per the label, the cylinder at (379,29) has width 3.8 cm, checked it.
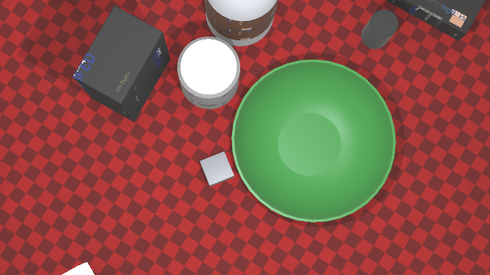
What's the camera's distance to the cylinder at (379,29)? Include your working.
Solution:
Actual span ≈ 3.8 cm, as given
Endpoints: (369, 20), (390, 38)
Span in pixels = √((390 − 369)² + (38 − 20)²) = 28 px
Focal length ≈ 1040 px
Distance = focal length × actual span / span in pixels = 1040 × 3.8 / 28 = 141.1 cm
